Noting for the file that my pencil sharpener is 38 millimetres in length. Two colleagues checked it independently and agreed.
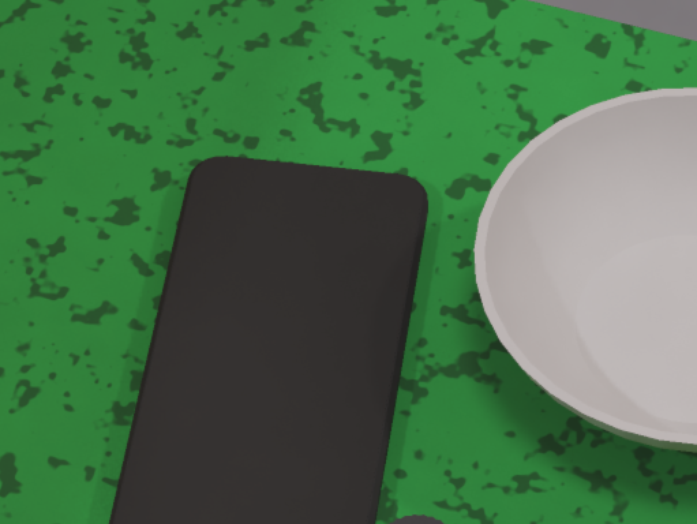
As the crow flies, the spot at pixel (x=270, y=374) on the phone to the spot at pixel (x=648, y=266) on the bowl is 121 millimetres.
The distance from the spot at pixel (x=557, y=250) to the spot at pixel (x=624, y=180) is 32 millimetres.
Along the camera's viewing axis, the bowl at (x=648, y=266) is 973 millimetres out.
